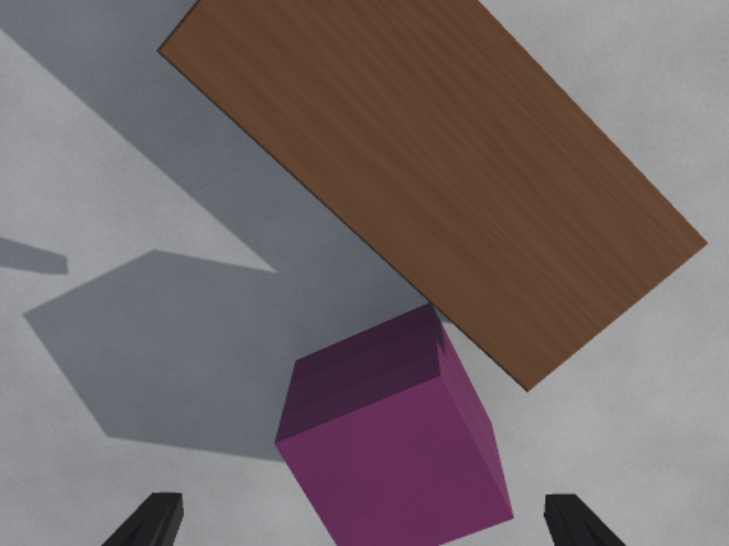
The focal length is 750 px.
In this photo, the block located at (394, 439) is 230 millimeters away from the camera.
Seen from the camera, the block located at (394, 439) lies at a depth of 230 millimeters.
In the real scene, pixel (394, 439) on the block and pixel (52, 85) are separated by 163 millimeters, point to point.
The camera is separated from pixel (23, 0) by 242 millimeters.
